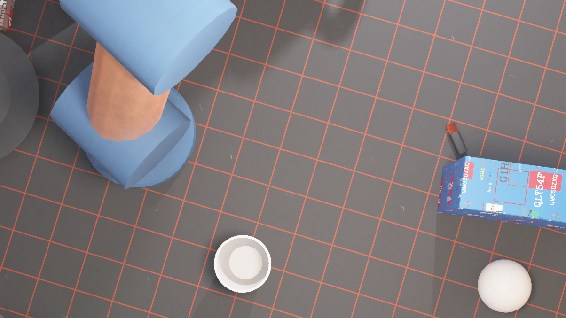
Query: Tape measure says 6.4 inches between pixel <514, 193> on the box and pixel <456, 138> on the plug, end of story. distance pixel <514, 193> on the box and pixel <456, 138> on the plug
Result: 6.4 inches
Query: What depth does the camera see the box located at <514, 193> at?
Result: Around 38.3 inches
